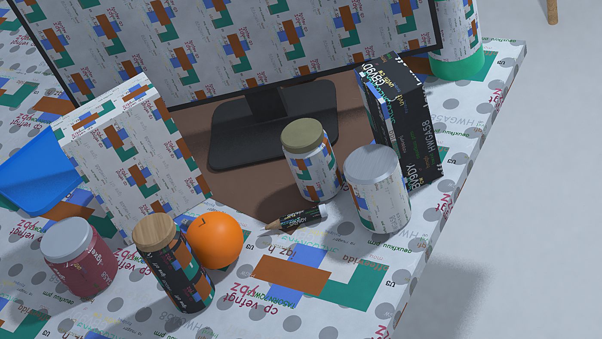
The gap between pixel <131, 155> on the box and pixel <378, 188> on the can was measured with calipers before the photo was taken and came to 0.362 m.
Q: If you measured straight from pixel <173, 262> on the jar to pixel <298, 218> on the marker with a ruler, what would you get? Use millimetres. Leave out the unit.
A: 208
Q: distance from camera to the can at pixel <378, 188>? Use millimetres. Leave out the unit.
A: 1003
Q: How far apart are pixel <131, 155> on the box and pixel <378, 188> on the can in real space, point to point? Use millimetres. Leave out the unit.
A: 362
